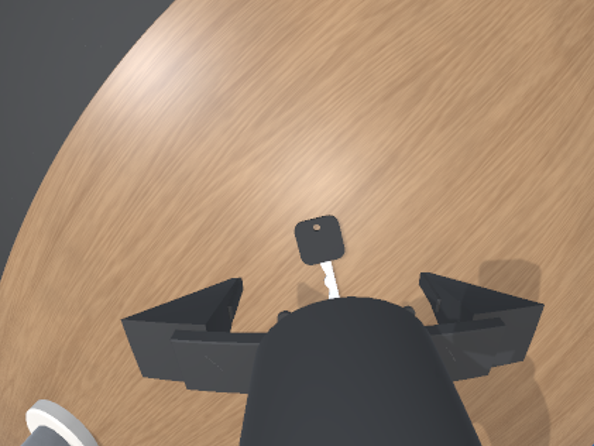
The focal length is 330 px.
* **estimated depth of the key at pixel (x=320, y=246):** 18.6 cm.
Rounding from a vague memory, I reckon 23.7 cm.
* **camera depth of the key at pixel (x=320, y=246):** 18.6 cm.
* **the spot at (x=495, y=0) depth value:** 15.4 cm.
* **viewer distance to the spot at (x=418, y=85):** 17 cm.
